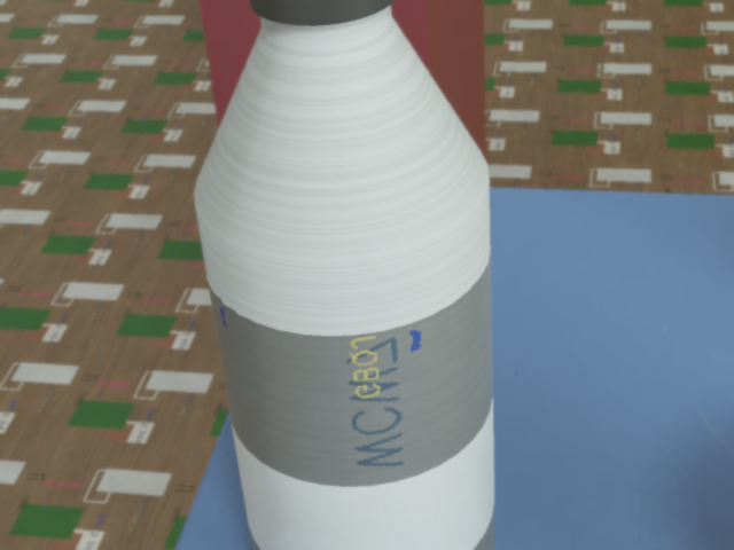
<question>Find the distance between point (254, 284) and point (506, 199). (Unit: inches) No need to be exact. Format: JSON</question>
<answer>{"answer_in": 10}</answer>
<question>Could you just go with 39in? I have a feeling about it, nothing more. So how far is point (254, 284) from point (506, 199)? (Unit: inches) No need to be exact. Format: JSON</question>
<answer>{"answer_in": 10}</answer>
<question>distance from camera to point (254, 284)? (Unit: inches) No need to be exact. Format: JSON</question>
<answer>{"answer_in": 10}</answer>
